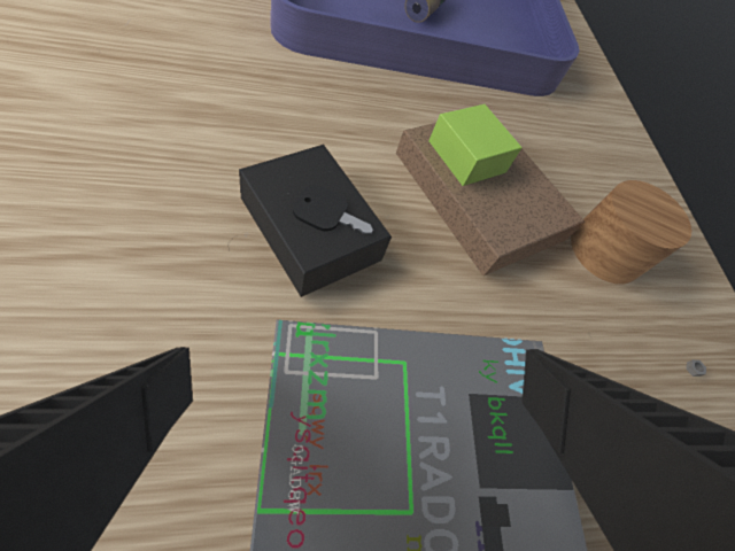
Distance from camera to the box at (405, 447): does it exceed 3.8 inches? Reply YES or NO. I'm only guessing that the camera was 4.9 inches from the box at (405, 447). YES
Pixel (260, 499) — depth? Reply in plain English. About 5.3 inches from the camera.
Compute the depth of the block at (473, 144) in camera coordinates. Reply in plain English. I'd estimate 11.3 inches.
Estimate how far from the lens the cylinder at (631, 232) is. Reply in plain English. 10.9 inches.
